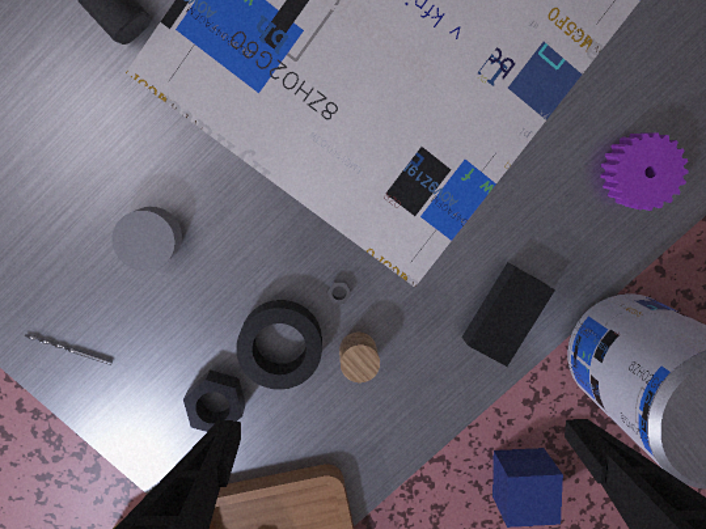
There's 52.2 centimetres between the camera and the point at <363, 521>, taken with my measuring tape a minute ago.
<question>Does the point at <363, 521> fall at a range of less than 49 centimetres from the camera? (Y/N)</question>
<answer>N.</answer>
